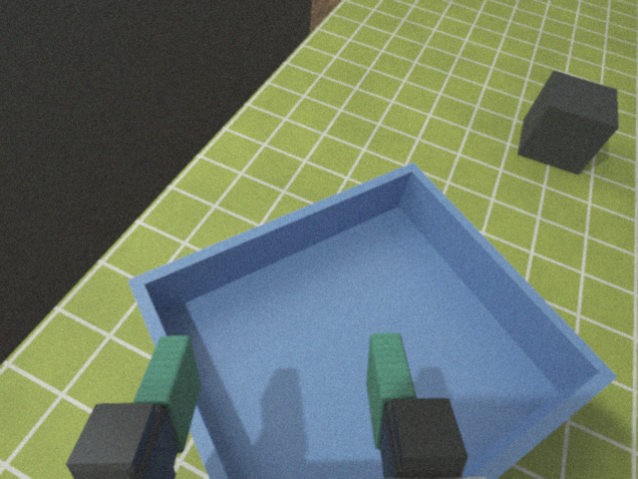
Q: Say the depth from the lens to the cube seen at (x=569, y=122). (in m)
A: I'd estimate 0.29 metres.
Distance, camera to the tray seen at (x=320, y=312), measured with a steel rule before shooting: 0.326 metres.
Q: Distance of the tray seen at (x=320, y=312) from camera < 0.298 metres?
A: no
